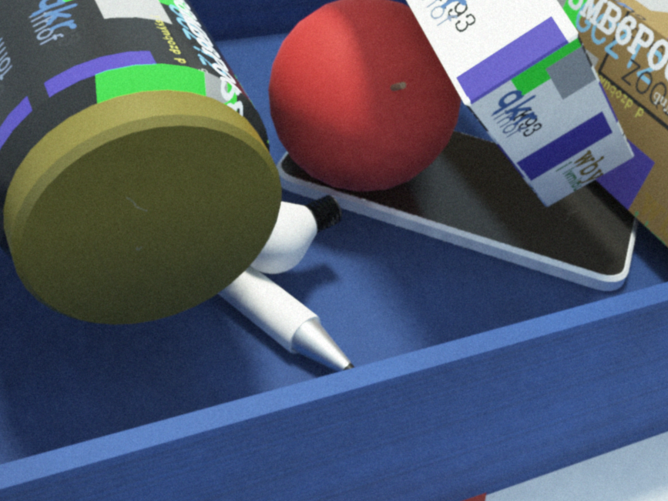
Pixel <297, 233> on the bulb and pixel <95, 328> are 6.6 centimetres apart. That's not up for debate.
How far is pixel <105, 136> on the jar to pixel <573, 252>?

18 centimetres.

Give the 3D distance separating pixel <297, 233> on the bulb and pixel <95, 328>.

6.6 centimetres.

